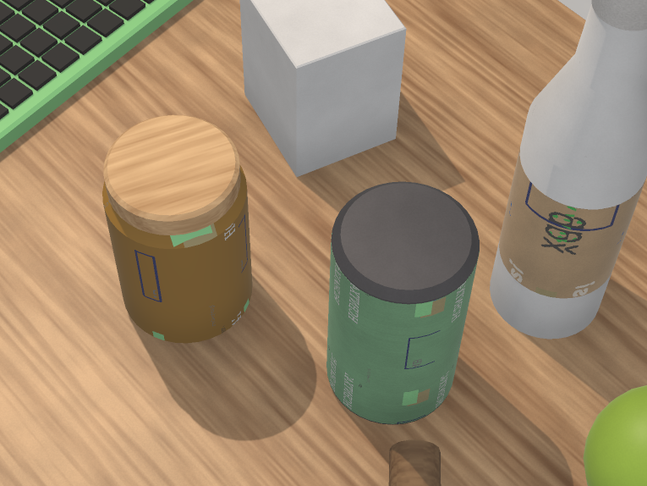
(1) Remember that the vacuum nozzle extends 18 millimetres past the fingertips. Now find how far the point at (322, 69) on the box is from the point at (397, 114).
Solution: Estimated: 78 millimetres.
